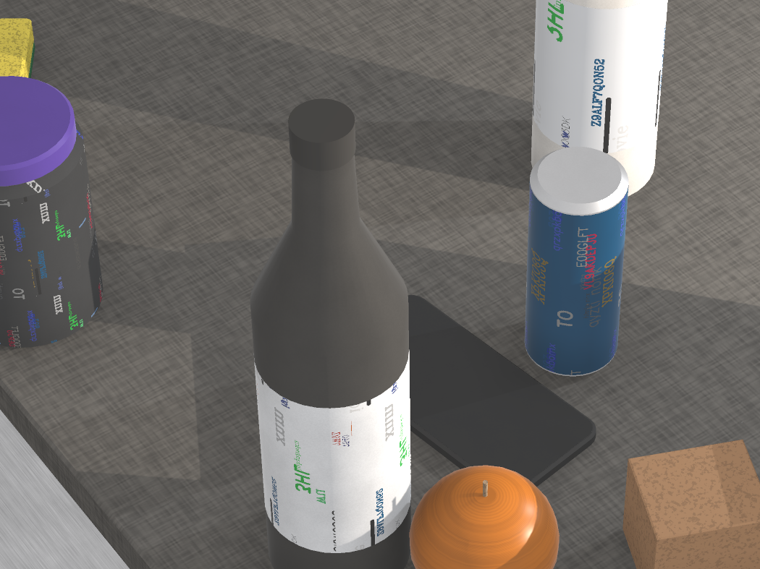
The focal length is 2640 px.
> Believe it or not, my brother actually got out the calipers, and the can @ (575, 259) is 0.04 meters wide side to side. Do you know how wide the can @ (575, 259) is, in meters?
0.04 meters
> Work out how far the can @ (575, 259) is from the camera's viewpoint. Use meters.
1.09 meters
